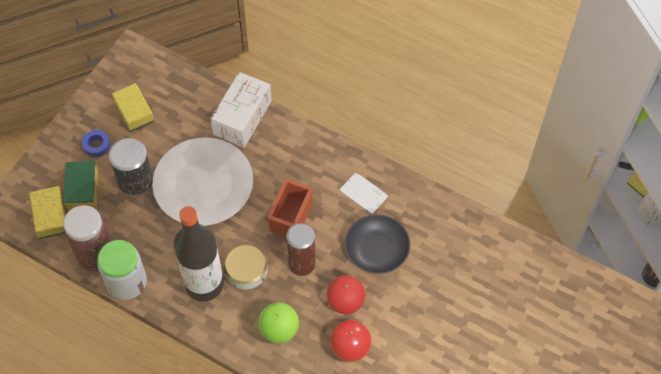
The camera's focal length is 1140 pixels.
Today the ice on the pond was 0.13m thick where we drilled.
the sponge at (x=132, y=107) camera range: 2.37m
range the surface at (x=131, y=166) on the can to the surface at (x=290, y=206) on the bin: 0.33m
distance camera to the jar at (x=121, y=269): 2.11m
